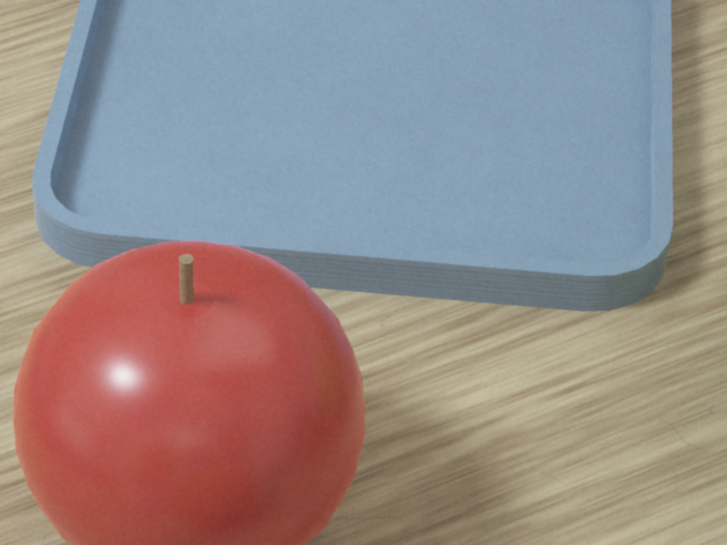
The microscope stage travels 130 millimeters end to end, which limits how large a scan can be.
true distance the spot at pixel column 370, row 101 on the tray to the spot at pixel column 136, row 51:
57 millimeters
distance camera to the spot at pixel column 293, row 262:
507 millimeters
